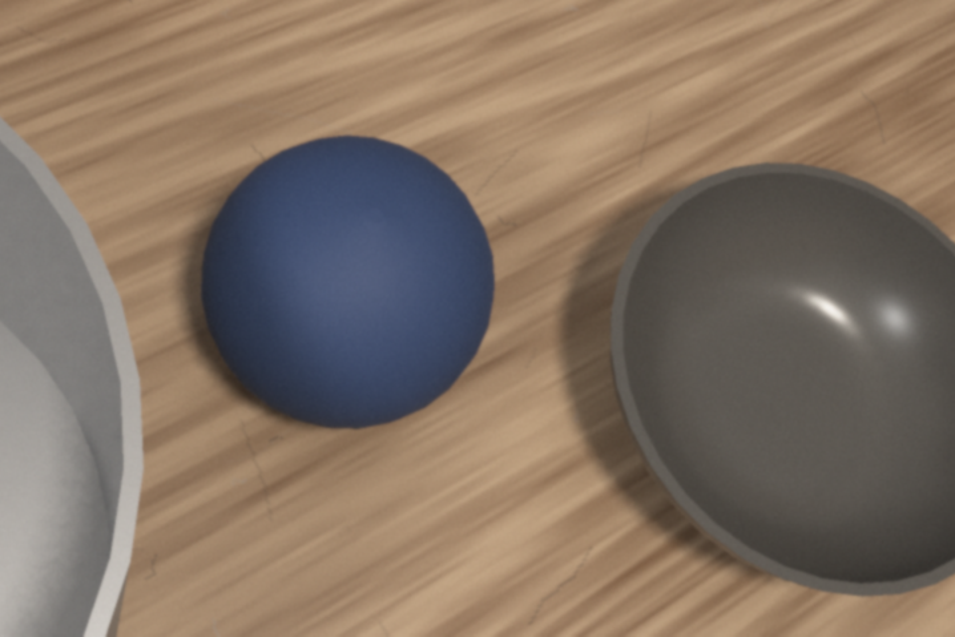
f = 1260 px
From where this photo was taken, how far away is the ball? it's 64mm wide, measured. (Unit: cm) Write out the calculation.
Physical size ≈ 6.4 cm (from the question)
Edges: (201, 282), (494, 282)
Size in pixels = 494 − 201 = 293 px
Distance from the camera = focal length × physical size ÷ size in pixels = 1260 × 6.4 ÷ 293 = 27.5 cm
